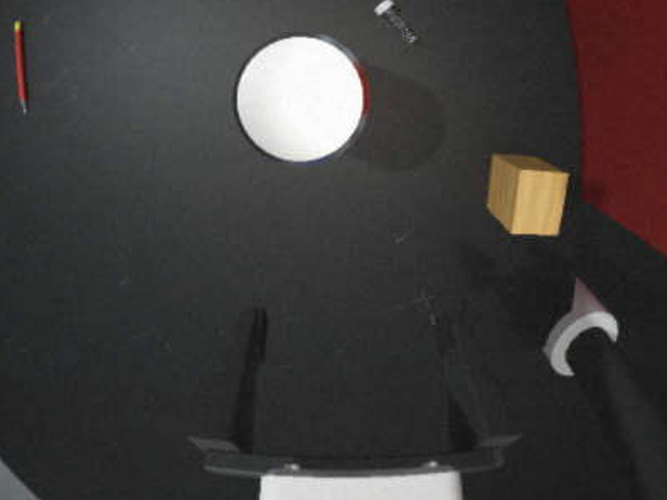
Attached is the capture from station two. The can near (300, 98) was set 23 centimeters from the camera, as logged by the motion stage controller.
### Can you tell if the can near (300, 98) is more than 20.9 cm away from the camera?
yes

